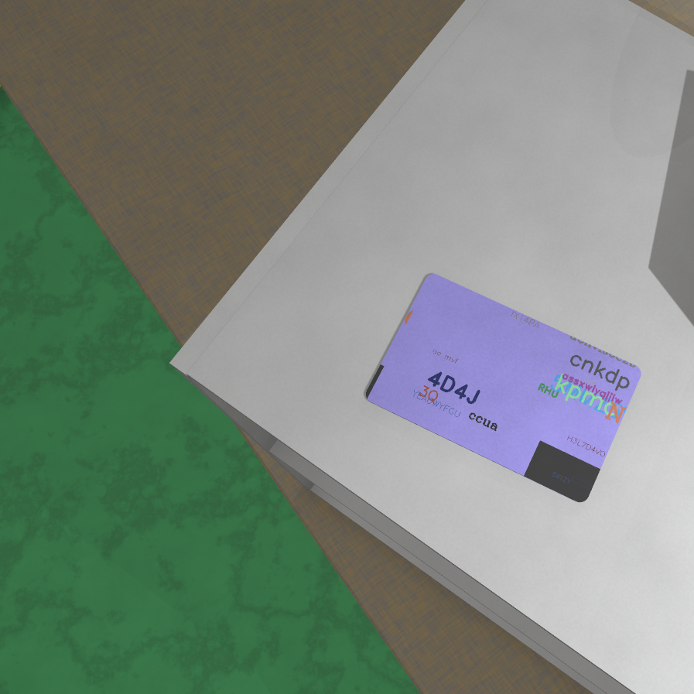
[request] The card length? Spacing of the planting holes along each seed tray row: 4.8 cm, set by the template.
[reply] Approximately 8.6 cm
